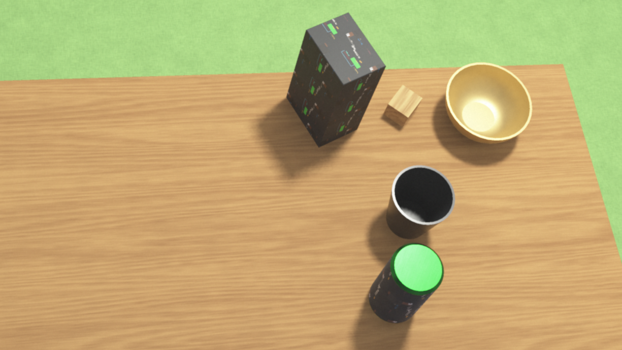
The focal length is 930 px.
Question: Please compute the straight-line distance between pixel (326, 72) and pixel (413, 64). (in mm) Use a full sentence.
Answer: The distance from pixel (326, 72) to pixel (413, 64) is 1206 millimetres.

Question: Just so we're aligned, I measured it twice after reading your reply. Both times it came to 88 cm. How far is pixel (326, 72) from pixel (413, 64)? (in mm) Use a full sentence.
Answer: A string stretched from pixel (326, 72) to pixel (413, 64) would measure 880 millimetres.

